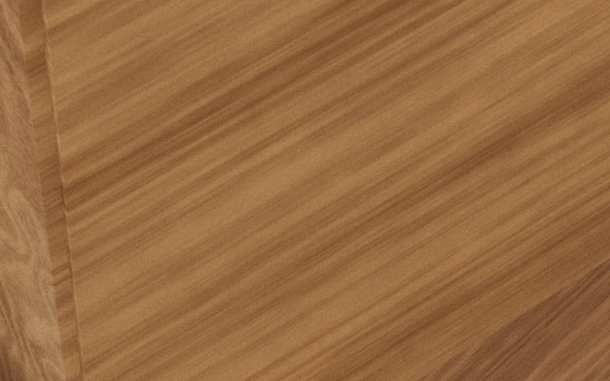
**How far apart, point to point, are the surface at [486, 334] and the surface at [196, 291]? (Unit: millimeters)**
273

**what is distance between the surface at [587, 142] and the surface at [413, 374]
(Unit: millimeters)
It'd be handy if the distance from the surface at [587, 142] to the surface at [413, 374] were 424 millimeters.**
155

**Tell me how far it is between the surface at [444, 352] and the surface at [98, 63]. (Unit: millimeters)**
423

